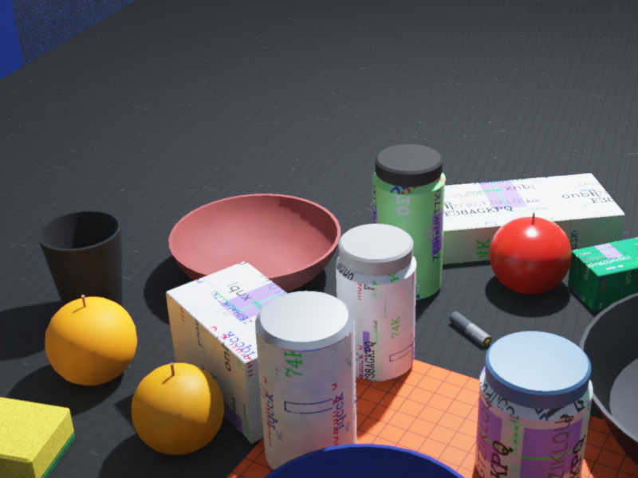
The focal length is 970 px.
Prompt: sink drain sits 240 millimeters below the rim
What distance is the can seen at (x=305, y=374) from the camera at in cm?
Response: 62.2

